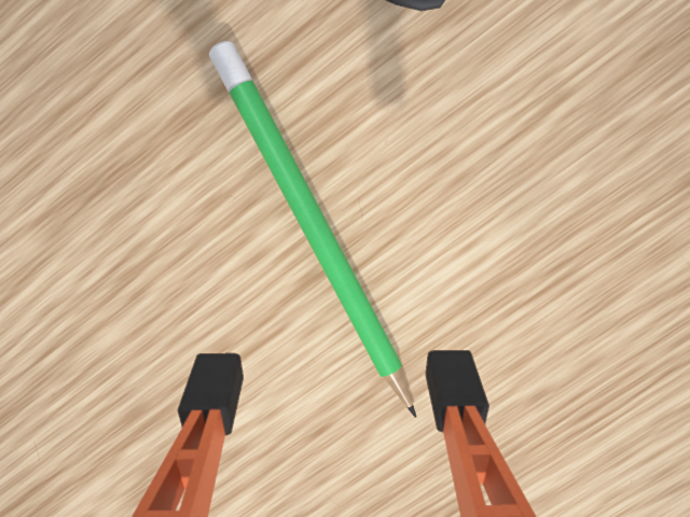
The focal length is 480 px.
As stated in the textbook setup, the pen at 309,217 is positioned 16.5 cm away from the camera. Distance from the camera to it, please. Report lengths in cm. 16.5 cm
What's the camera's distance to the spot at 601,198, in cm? 17 cm
